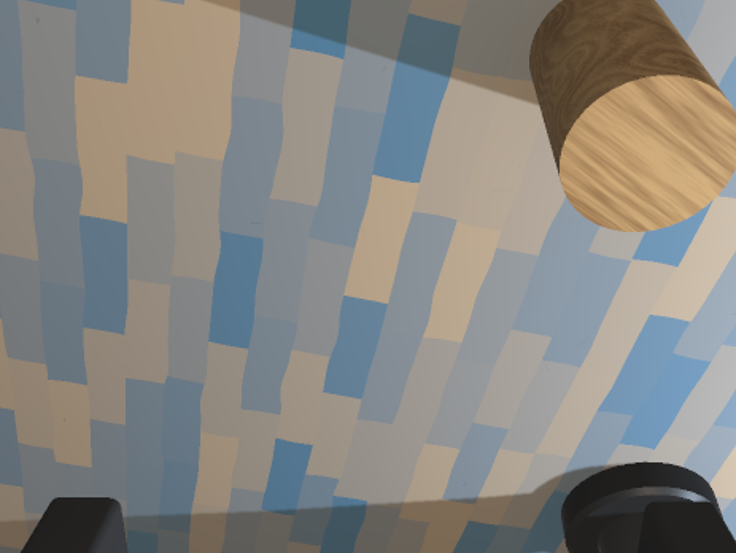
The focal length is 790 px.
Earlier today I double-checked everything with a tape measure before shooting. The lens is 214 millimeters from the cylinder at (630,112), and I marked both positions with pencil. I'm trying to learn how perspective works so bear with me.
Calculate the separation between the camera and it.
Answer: 214 millimeters.
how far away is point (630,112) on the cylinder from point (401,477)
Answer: 276 millimeters.
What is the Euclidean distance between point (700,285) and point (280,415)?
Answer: 214 millimeters.
